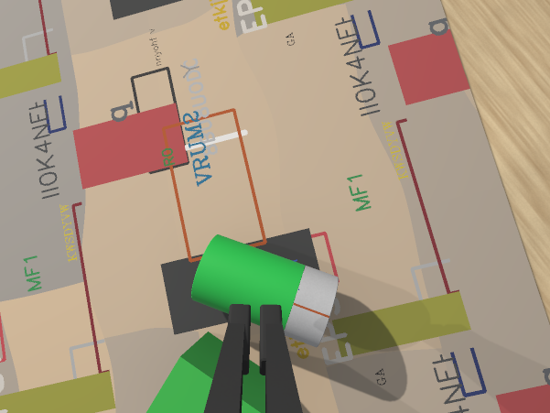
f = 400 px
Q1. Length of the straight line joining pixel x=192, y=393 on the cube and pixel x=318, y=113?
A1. ~14.5 centimeters

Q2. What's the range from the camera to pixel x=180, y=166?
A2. Approximately 21.4 centimeters.

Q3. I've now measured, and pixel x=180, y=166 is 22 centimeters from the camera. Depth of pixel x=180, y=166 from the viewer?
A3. It's 22 centimeters away.

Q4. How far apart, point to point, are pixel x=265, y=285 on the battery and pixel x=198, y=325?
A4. 5.7 centimeters

